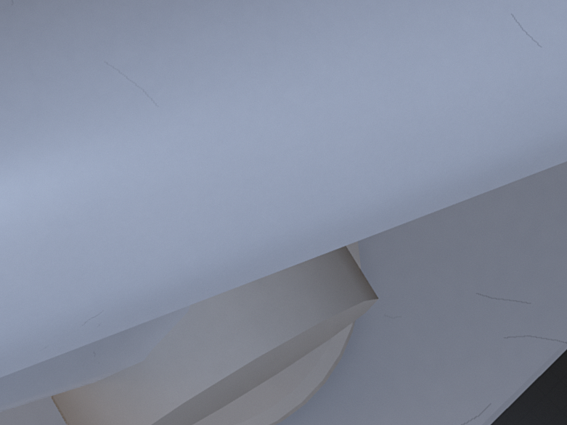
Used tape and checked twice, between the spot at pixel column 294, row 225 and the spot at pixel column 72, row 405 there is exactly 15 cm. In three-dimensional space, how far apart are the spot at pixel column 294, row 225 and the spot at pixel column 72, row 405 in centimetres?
15
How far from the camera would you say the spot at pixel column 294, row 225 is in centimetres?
18
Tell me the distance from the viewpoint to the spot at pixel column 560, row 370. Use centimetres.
116
